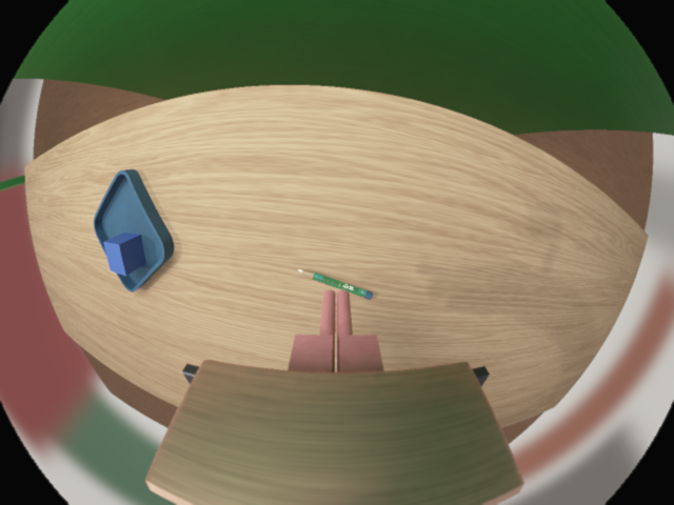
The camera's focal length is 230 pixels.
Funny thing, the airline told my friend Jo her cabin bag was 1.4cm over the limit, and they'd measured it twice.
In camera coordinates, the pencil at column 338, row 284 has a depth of 24.6cm.
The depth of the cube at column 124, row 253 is 21.1cm.
